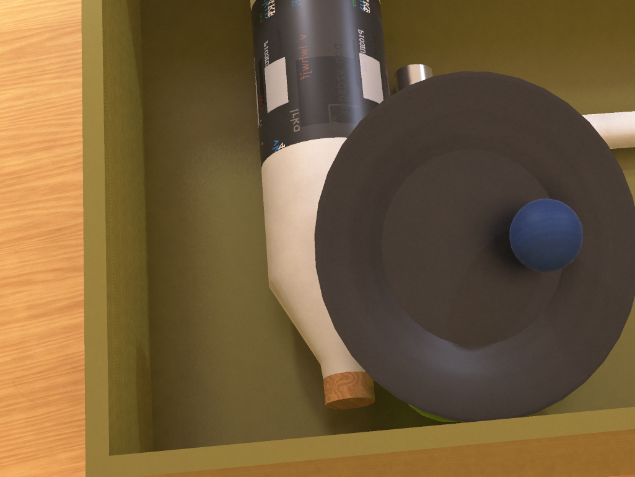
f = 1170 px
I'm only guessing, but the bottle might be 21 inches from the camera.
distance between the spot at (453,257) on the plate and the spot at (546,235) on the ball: 2.3 inches
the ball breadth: 1.6 inches
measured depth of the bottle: 28.4 inches
